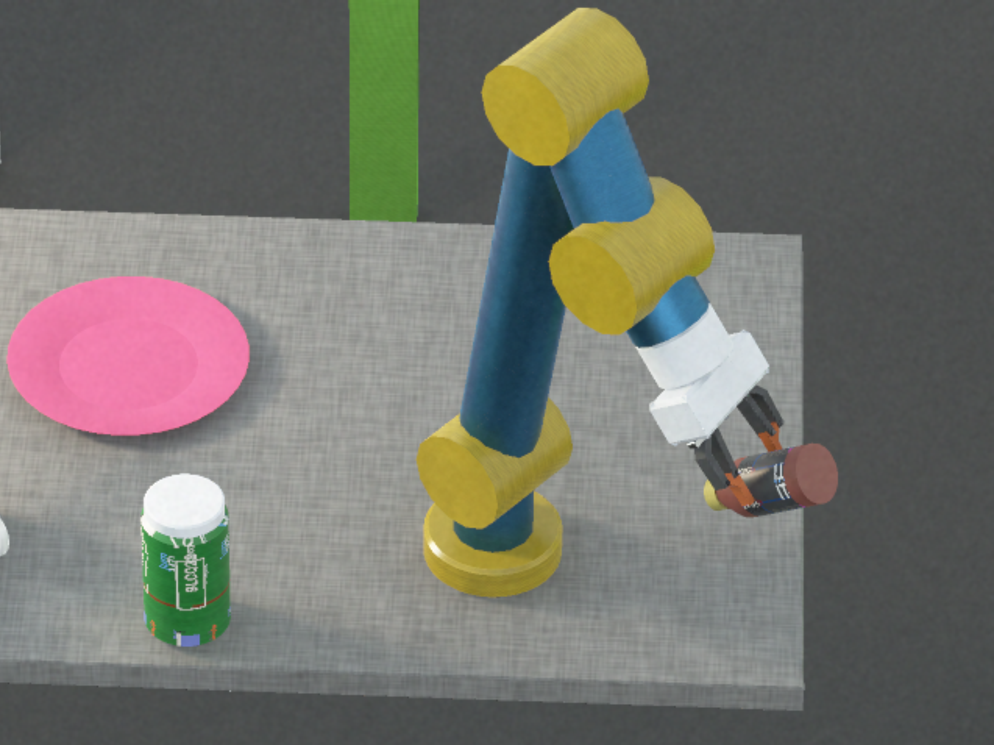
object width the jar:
0.08 meters
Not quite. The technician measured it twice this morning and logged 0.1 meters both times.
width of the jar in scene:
0.1 meters
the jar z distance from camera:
6.9 meters
